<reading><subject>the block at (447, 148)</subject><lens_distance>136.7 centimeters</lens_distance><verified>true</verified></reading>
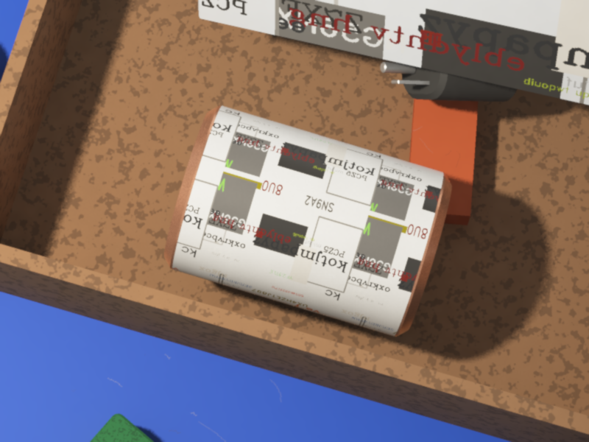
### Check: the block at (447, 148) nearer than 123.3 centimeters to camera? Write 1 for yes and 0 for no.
0

